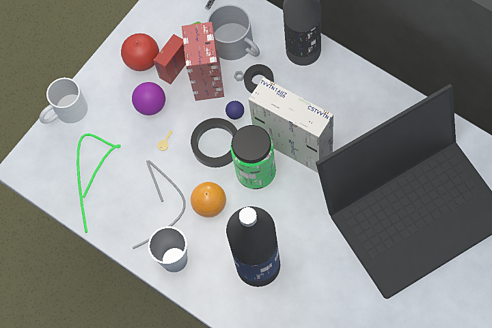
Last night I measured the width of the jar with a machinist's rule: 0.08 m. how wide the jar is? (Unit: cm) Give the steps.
Real size ≈ 8.0 cm (given)
So the width is 8.0 cm.
